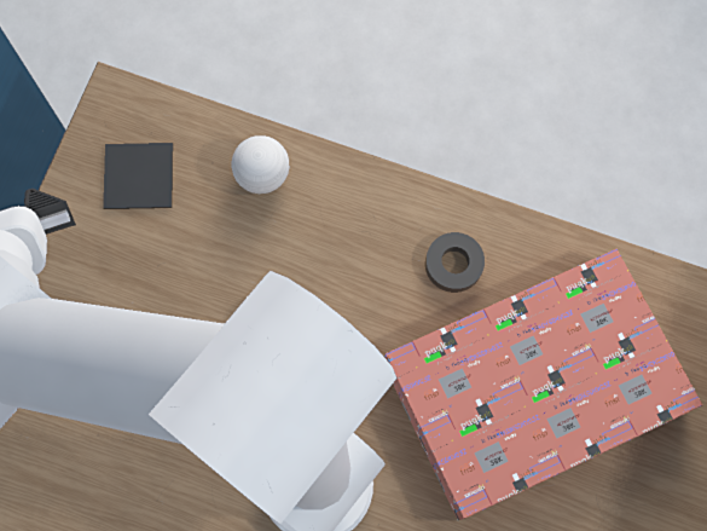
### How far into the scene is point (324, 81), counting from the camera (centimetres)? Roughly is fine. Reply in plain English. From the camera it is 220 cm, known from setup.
220 cm from the camera.

